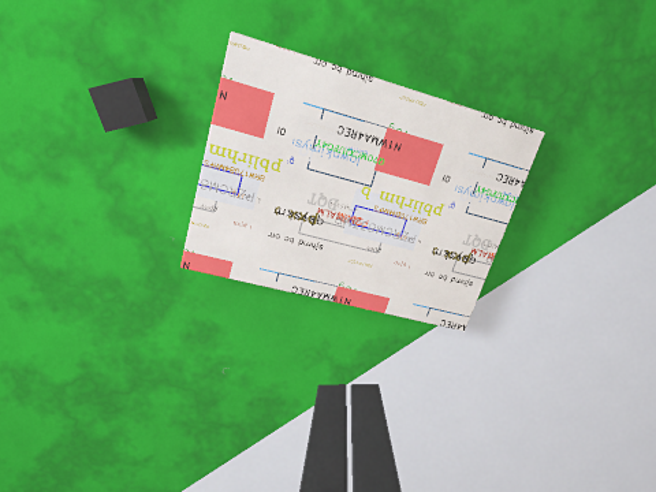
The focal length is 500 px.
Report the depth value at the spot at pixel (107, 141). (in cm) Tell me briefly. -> Somewhere near 32.3cm.
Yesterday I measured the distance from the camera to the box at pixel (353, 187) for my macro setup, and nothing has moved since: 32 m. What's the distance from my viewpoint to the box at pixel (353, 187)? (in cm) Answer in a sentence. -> That 32 m doesn't fit this picture. I'd estimate 32cm.
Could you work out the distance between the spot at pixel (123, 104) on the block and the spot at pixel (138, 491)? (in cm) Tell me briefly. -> 30.9cm
